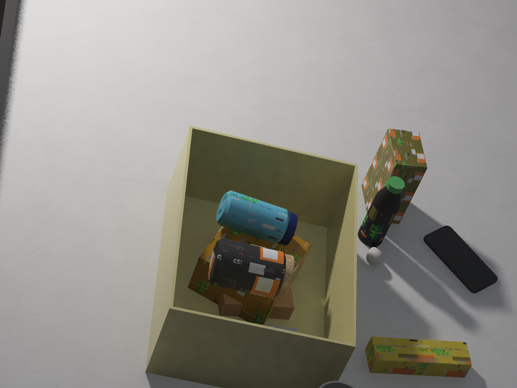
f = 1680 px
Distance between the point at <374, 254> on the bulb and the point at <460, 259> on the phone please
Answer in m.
In the real scene, the point at <374, 254> on the bulb and the point at <460, 259> on the phone are separated by 0.18 metres, point to point.

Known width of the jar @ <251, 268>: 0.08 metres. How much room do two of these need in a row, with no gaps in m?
That comes to 0.16 metres.

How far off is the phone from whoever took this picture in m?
The z-distance from the camera to the phone is 3.18 metres.

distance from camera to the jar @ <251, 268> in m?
Along the camera's viewing axis, the jar @ <251, 268> is 2.8 metres out.

